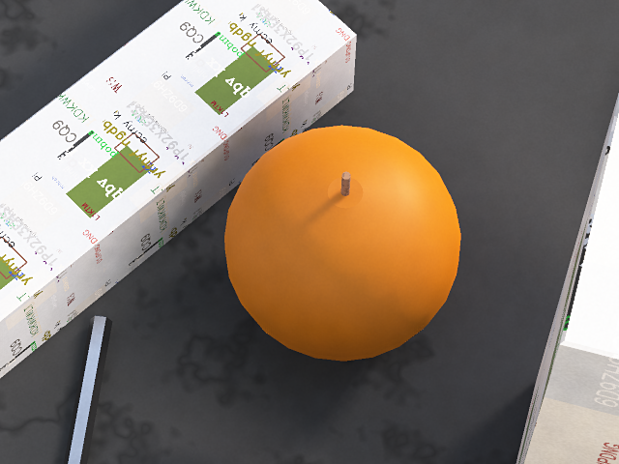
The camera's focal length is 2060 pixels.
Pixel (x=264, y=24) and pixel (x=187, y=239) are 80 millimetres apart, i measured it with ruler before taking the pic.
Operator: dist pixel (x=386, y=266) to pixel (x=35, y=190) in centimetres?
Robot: 12.4cm
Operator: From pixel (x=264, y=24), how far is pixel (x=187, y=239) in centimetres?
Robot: 8cm
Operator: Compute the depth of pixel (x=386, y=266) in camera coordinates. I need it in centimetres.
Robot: 64.8cm
